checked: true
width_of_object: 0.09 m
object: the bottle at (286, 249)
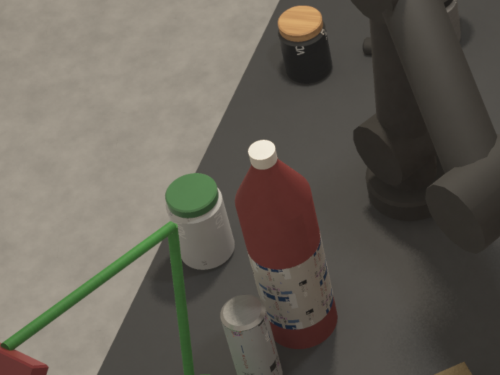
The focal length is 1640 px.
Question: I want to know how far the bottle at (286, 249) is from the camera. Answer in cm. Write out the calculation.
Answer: Physical size ≈ 9.0 cm, as given
Opposite edges: (247, 252), (320, 236)
Size in the image = √((320 - 247)² + (252 - 236)²) = 75 px
Distance from the camera = focal length · physical size / size in the image = 1640 · 9.0 / 75 = 196.8 cm
